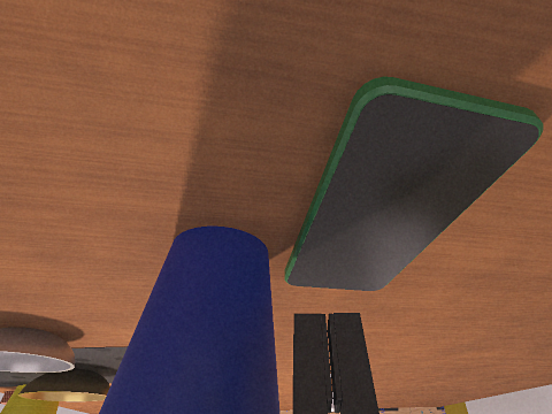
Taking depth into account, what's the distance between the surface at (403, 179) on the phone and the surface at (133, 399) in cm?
About 12.4 cm

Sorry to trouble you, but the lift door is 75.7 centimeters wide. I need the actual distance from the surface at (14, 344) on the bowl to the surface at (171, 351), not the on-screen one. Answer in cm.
About 22.9 cm

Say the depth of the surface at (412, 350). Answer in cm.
About 36.3 cm

